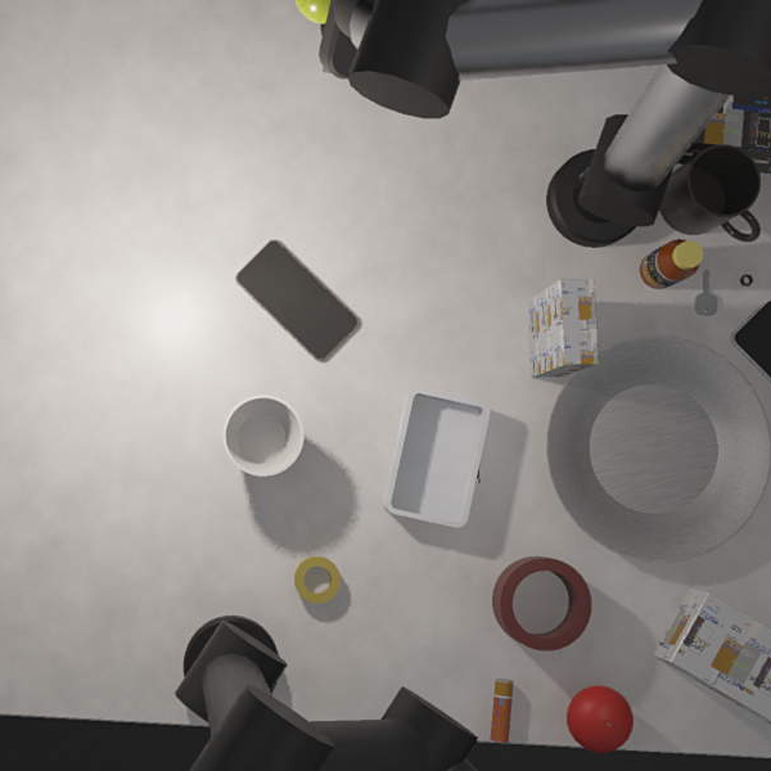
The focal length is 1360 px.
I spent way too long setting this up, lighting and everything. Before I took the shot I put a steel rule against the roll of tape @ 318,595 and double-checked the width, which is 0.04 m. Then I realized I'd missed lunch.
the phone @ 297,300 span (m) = 0.11
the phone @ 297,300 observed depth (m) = 1.24
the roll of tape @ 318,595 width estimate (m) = 0.04
